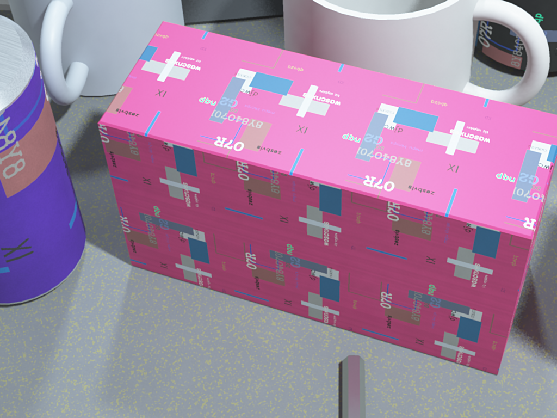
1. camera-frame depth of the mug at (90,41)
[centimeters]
53.5
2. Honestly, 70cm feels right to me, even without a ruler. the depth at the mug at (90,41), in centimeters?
53.5
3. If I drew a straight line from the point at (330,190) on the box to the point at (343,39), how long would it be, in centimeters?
9.7
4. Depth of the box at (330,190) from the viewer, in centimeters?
40.3
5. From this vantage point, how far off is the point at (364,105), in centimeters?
42.4
